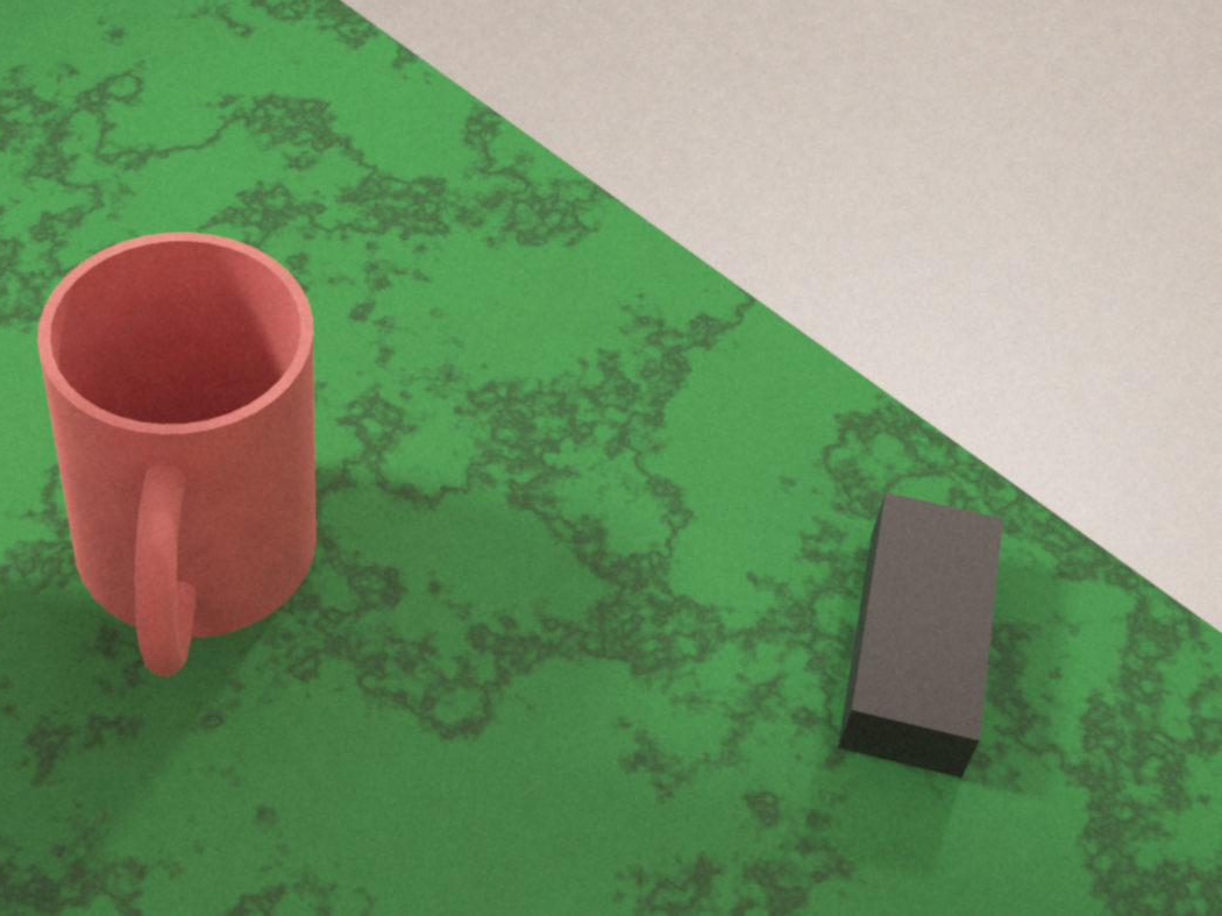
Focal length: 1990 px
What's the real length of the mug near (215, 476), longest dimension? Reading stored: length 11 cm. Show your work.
True span = 11.0 cm, as given
No estimate is needed, so the answer is 11.0 cm.
